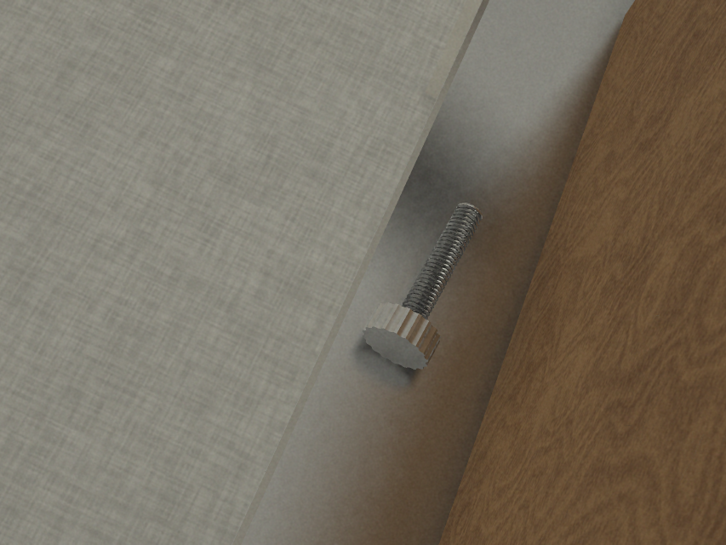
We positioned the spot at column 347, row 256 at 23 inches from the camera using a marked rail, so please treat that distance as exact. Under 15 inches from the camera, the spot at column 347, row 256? no
